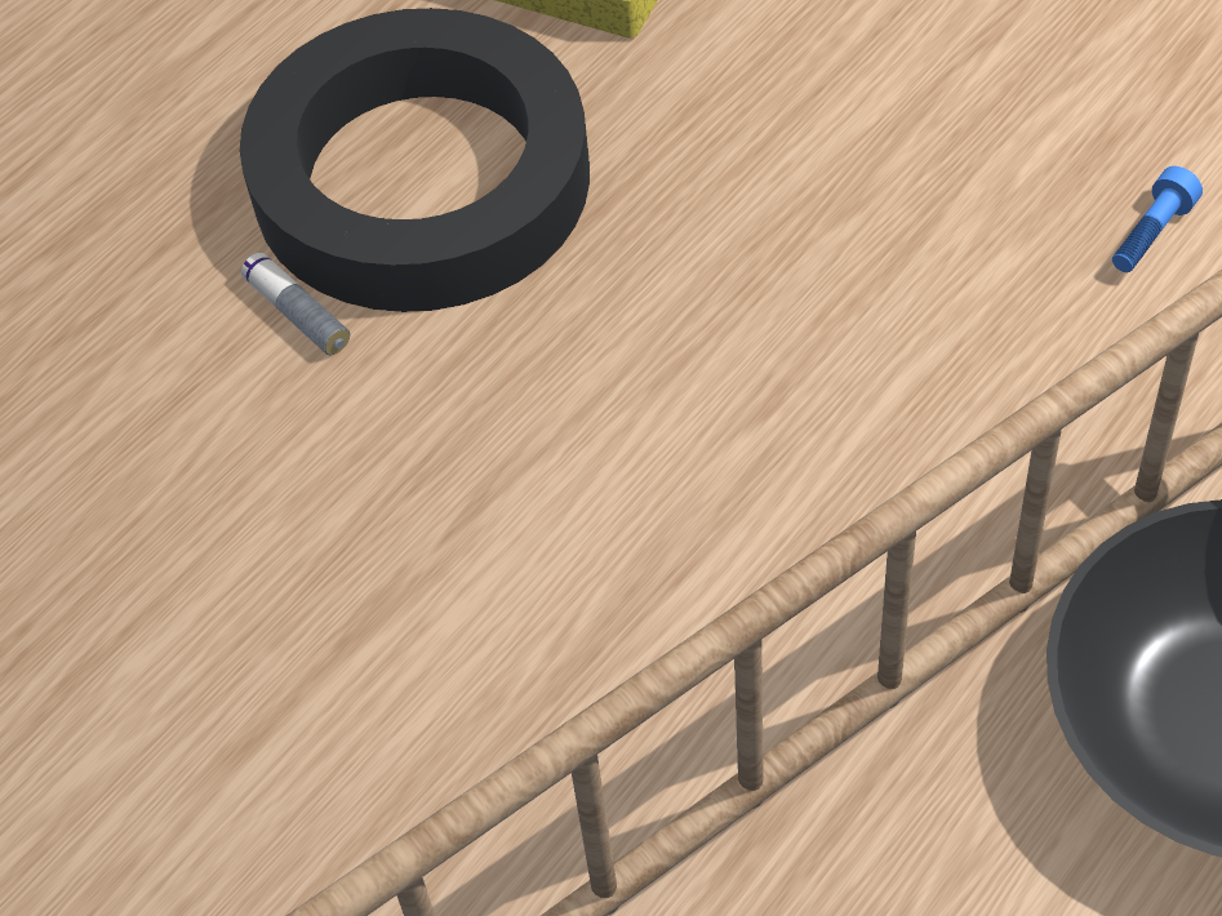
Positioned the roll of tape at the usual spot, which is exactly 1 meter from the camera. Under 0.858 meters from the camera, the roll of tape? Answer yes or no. No.
